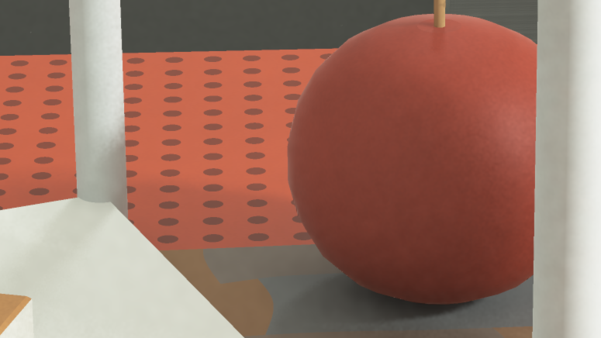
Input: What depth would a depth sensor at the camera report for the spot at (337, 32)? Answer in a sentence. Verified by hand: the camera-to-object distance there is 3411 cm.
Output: 3411 cm can't be right. It looks like about 3411 mm.
